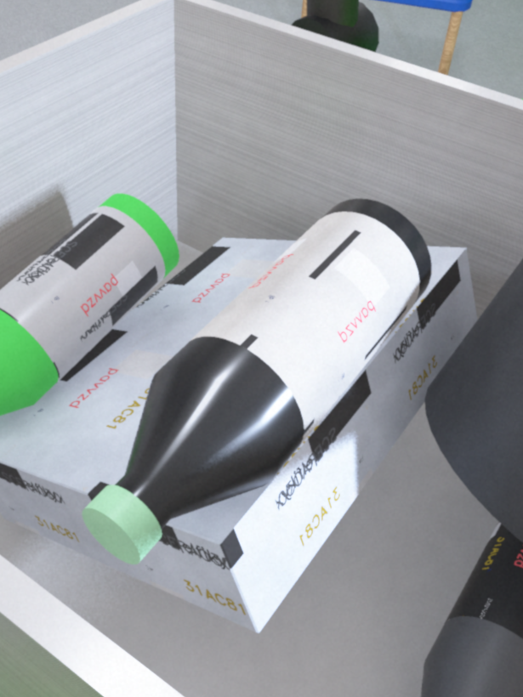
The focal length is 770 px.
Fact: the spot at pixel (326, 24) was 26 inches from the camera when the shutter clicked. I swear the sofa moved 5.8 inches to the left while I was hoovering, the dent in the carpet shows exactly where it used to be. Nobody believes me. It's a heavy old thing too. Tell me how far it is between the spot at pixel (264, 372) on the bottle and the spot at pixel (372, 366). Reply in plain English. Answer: The direct distance between the spot at pixel (264, 372) on the bottle and the spot at pixel (372, 366) works out to 4.3 inches.
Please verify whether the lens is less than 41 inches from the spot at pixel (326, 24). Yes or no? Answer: Yes.
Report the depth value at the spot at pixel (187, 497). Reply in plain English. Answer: Along the camera's viewing axis, the spot at pixel (187, 497) is 12.3 inches out.
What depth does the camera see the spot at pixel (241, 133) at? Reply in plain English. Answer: The depth at the spot at pixel (241, 133) is 23.1 inches.
